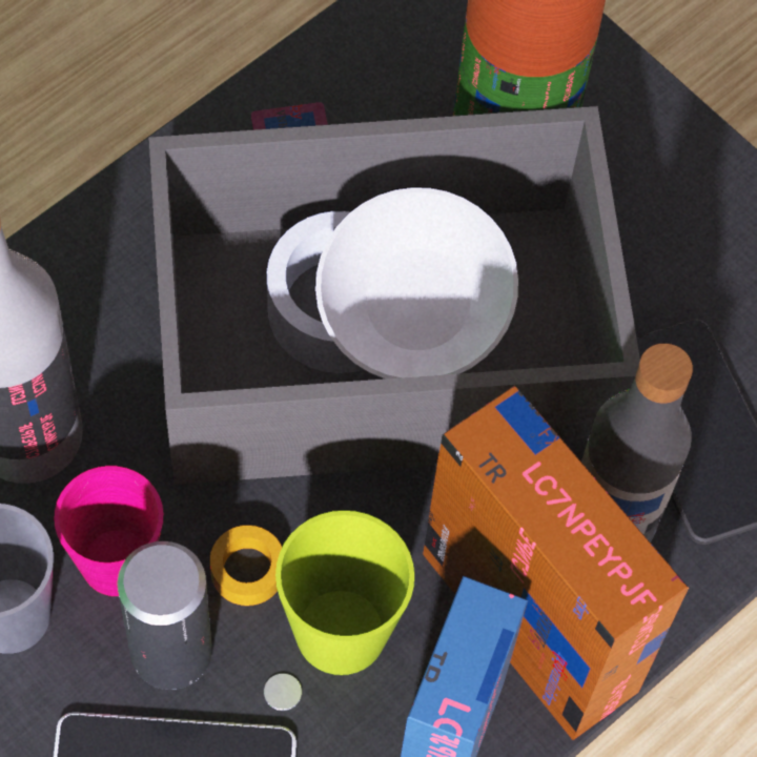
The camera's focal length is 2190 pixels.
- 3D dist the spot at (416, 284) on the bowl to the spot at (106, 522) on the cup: 0.26 meters.
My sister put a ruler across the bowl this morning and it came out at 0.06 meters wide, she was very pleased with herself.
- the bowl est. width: 0.06 meters.
